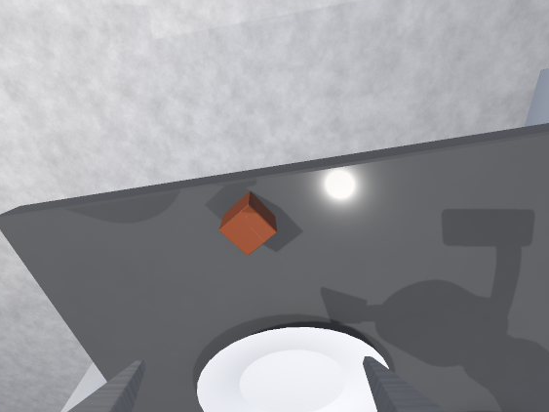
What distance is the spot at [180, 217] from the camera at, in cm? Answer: 19.8
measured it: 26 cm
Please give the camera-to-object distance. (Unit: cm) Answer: 26
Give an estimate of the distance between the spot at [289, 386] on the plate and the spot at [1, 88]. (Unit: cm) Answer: 144.5
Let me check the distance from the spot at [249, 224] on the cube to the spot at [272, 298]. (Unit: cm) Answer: 13.3
